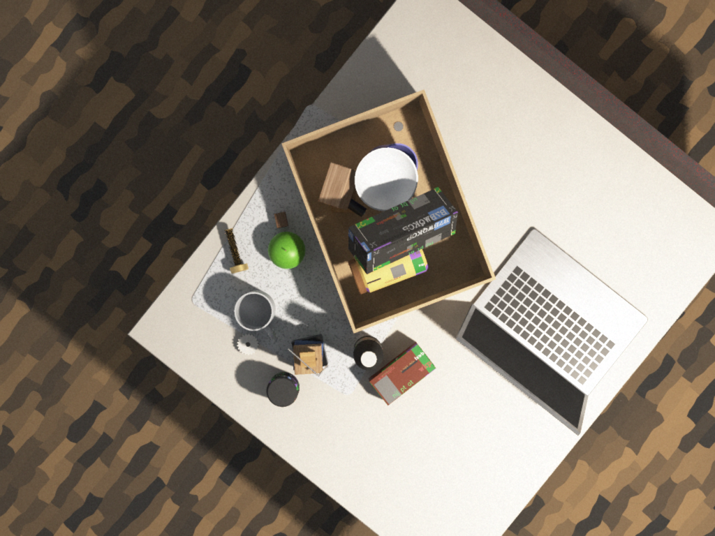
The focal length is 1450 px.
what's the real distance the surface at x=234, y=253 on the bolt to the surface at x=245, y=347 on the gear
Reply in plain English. The distance is about 0.2 metres.
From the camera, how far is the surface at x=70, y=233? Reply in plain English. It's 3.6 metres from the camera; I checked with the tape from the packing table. It's 3.6 metres away.
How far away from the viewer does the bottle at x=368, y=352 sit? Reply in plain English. It's 2.76 metres away.
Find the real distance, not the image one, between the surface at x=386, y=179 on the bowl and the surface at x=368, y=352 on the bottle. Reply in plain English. 0.36 metres
